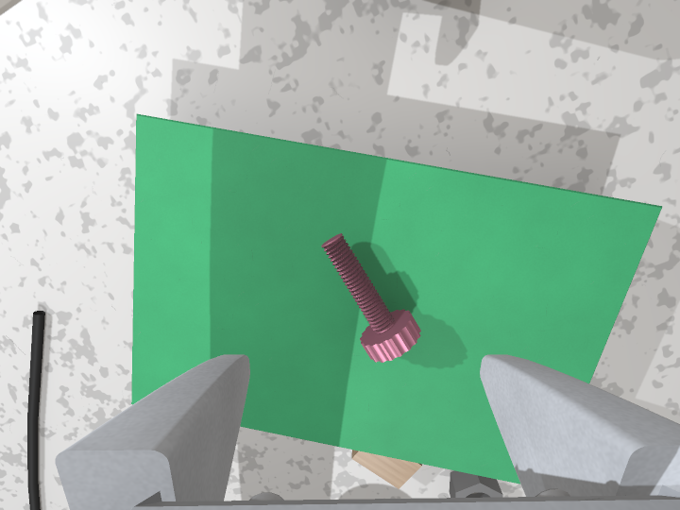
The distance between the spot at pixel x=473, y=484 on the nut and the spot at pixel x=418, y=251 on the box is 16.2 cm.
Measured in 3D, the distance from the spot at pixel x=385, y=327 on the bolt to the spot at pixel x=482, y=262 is 5.2 cm.
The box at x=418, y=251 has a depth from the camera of 15.4 cm.
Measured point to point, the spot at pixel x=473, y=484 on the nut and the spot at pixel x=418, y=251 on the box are 16.2 cm apart.
